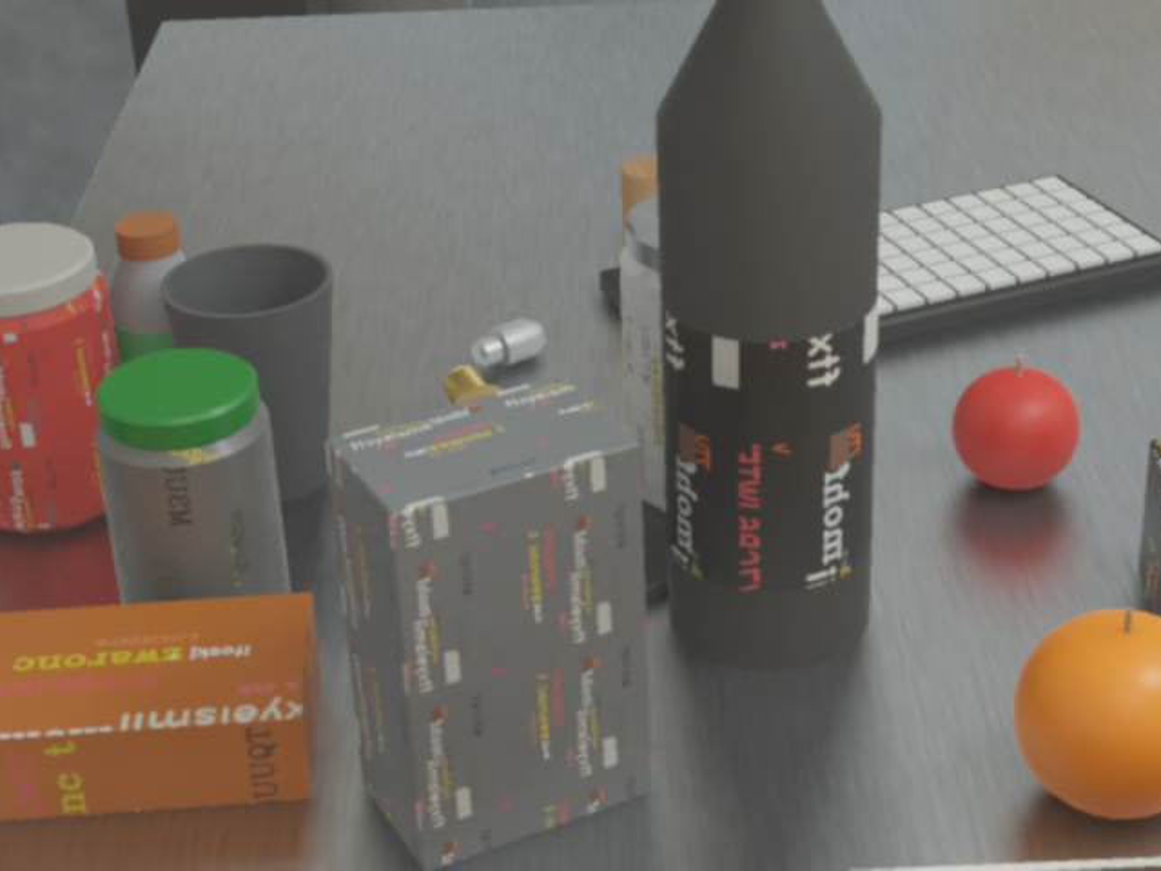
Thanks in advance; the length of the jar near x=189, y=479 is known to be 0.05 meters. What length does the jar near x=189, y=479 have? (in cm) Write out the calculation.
Physical size = 5.0 cm (from the question)
So the length is 5.0 cm.
